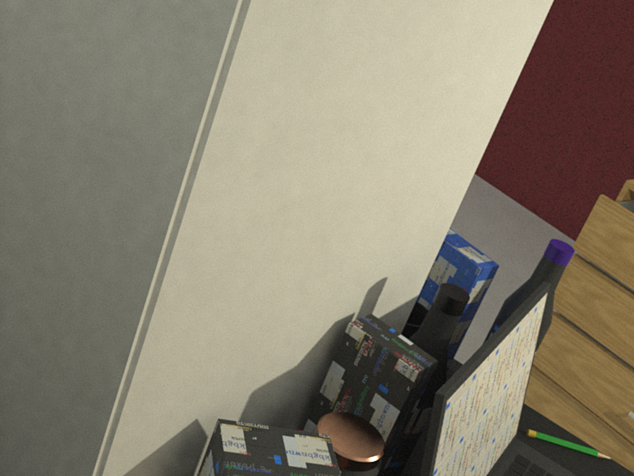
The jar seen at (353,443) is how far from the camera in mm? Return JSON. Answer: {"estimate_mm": 784}
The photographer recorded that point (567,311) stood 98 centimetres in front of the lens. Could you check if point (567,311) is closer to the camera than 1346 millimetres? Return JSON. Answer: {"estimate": true}
